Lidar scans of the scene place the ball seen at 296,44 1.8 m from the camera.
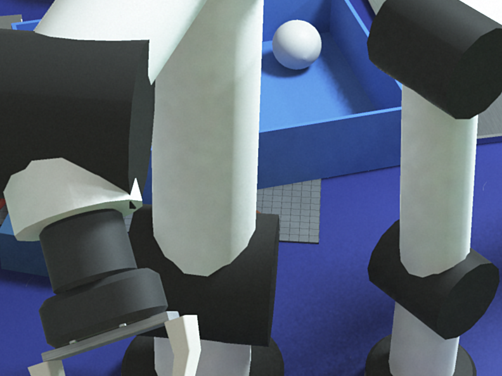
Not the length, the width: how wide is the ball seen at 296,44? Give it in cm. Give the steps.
Depth = 180.0 cm (from the question)
Edge pixels: (272, 44), (321, 44)
Span in the image = 321 − 272 = 49 px
Focal length ≈ 1470 px
Physical span = depth × span in the image ÷ focal length = 180.0 × 49 ÷ 1470 = 6.0 cm
